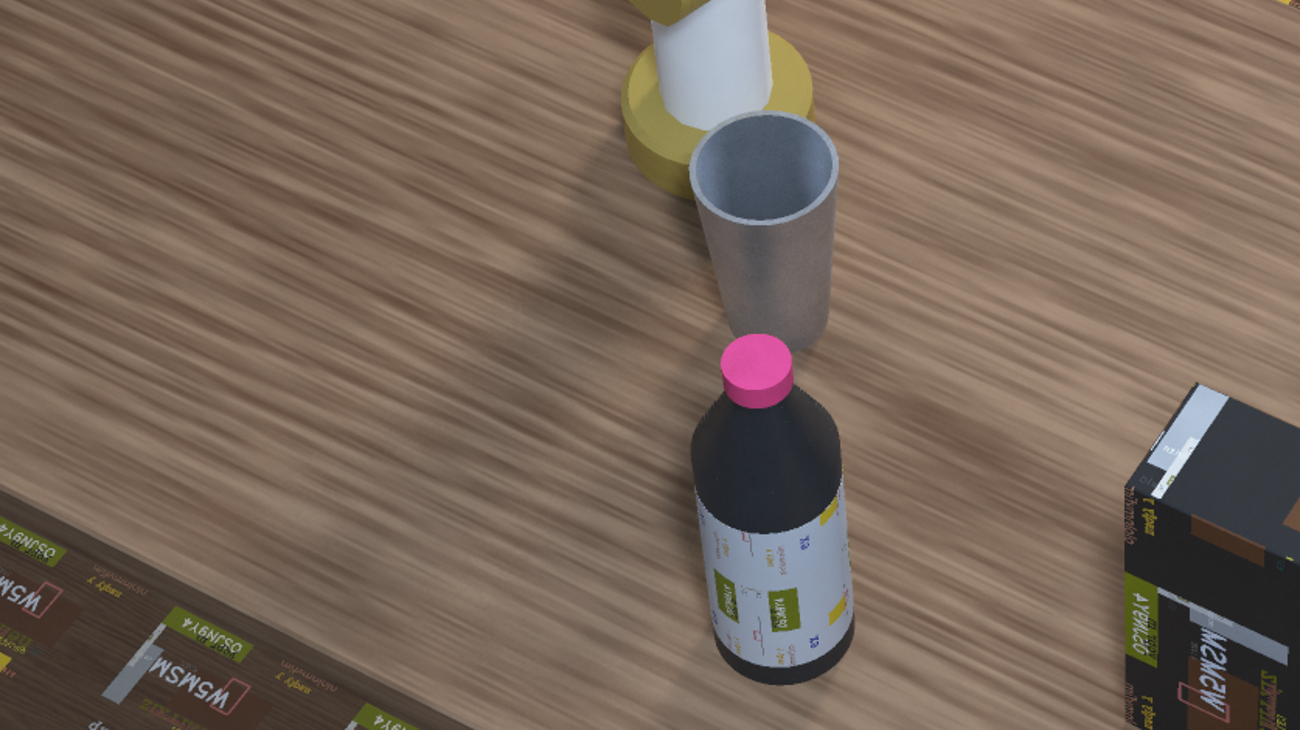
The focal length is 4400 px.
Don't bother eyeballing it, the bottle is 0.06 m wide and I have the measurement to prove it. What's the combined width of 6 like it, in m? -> 0.36 m.
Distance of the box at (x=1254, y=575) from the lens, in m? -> 1.76 m.
